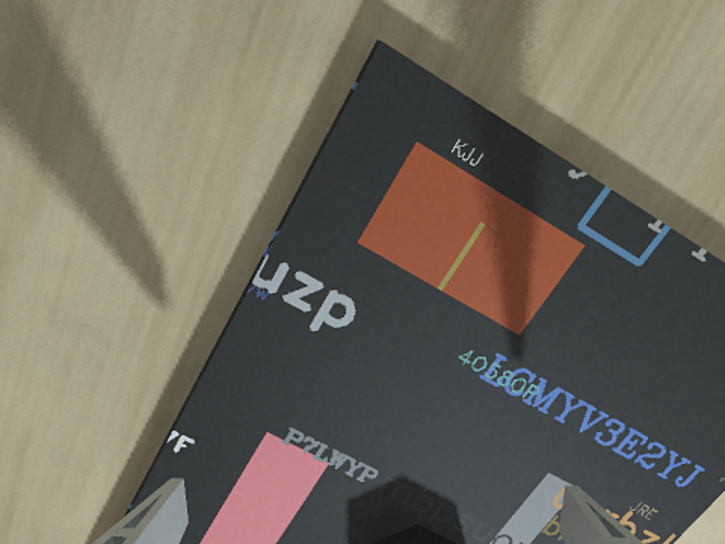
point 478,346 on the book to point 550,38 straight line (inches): 3.2
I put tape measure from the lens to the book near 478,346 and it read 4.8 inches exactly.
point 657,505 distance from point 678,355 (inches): 2
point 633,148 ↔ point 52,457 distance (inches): 7.7
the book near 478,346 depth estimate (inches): 4.8
